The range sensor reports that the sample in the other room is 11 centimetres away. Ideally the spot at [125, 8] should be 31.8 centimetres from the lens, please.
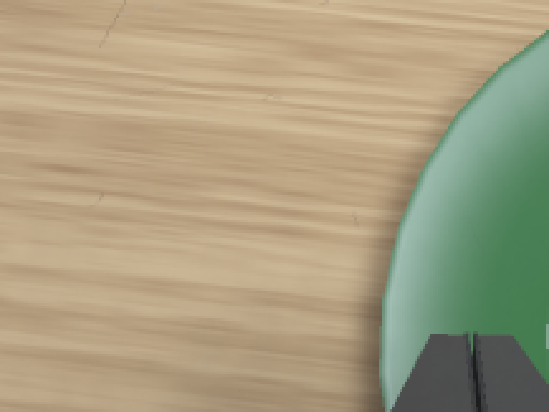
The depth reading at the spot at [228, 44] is 29.8 centimetres.
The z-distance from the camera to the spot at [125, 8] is 30.6 centimetres.
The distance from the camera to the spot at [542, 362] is 25.8 centimetres.
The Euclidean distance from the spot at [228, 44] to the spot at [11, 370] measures 12 centimetres.
